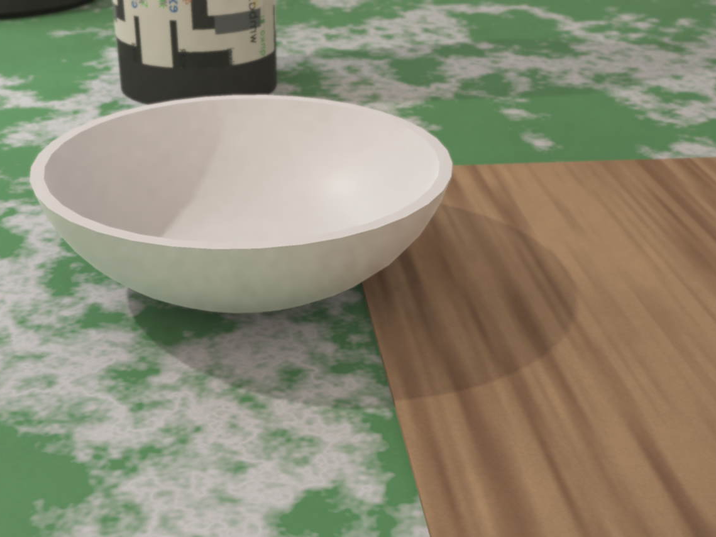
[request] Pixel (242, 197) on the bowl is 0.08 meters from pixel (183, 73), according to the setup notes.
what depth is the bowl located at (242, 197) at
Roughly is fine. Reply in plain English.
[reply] Depth: 0.22 meters.
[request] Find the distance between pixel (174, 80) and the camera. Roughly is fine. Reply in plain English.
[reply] The depth is 0.29 meters.
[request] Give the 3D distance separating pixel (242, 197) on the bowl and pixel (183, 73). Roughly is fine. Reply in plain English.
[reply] I get 0.08 meters.
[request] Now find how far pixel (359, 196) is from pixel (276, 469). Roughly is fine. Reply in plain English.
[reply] 0.08 meters
